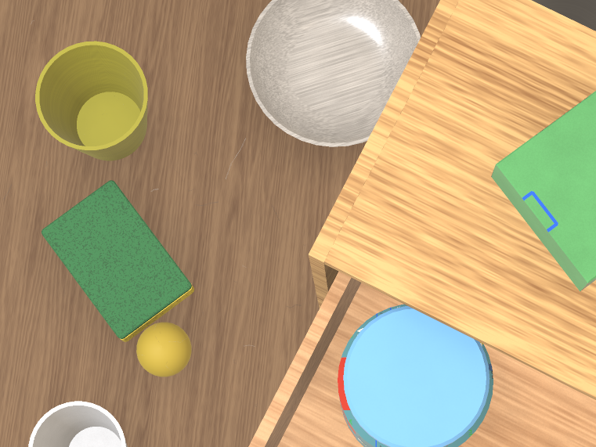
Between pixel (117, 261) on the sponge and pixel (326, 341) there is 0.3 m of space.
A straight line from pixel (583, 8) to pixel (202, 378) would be 0.36 m long.
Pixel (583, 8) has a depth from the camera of 1.1 m.
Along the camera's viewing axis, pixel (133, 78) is 1.108 m out.
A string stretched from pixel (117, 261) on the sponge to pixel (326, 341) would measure 0.3 m.
